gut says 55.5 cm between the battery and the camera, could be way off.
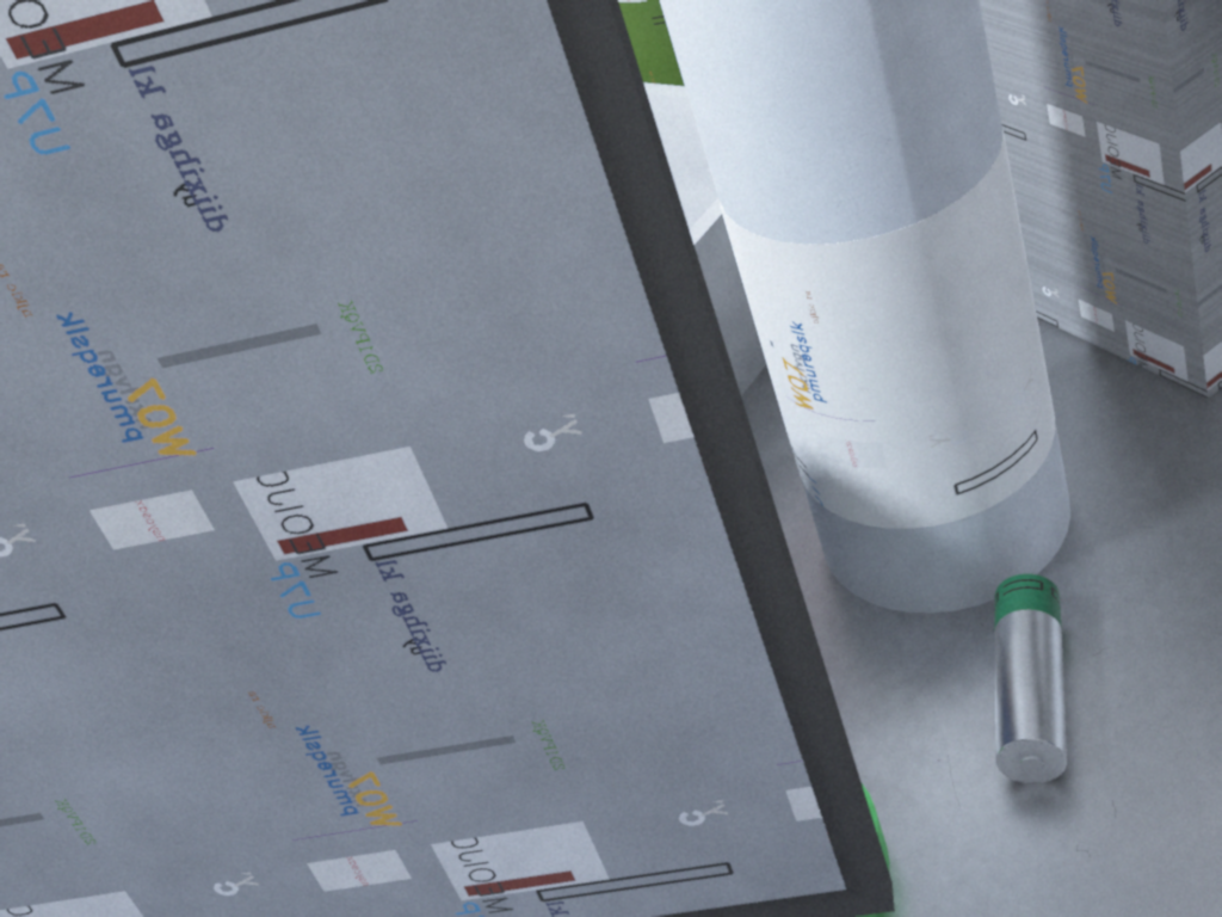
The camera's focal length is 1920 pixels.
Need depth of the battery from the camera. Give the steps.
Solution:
Real size ≈ 2.0 cm
Edge pixels: (995, 678), (1062, 678)
Size in pixels = 1062 - 995 = 67 px
Distance from the camera = focal length * real size / size in pixels = 1920 * 2.0 / 67 = 57.3 cm
